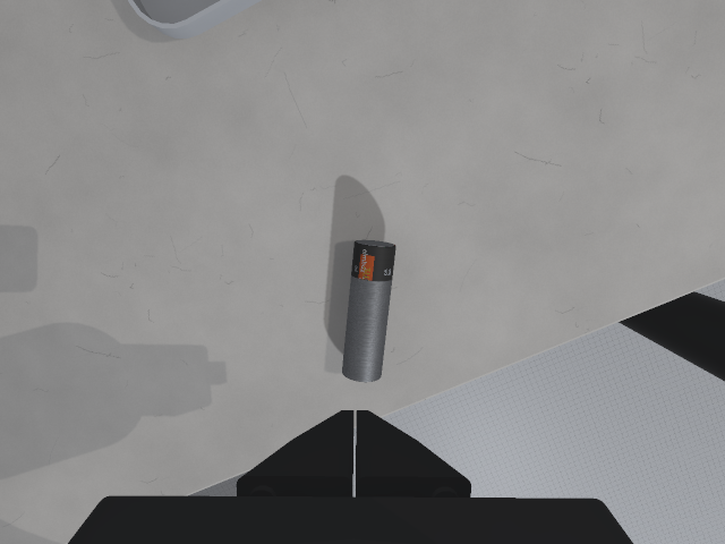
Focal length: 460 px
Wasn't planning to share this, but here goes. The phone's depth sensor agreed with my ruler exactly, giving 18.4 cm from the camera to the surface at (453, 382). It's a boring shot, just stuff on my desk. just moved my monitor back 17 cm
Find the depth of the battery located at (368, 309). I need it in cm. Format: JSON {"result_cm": 16.2}
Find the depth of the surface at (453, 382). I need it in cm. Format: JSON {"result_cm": 18.4}
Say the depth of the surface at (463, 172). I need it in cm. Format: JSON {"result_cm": 16.8}
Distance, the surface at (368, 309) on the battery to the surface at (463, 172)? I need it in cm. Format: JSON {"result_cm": 6.1}
